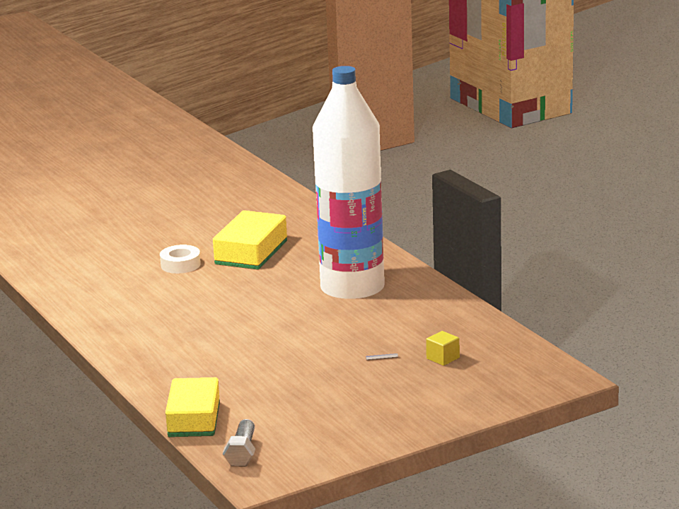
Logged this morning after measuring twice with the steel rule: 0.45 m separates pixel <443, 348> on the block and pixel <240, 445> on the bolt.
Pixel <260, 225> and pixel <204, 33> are 3.87 m apart.
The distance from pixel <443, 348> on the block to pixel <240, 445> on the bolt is 0.45 m.
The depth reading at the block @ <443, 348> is 3.06 m.
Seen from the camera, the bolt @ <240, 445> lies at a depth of 2.78 m.
